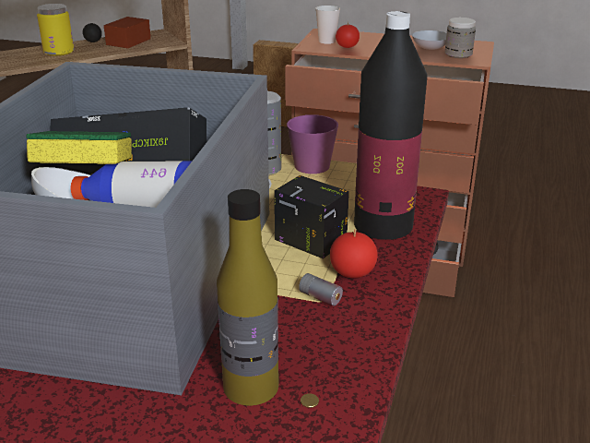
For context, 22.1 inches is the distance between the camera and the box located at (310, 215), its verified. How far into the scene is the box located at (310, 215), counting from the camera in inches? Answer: 22.1 inches
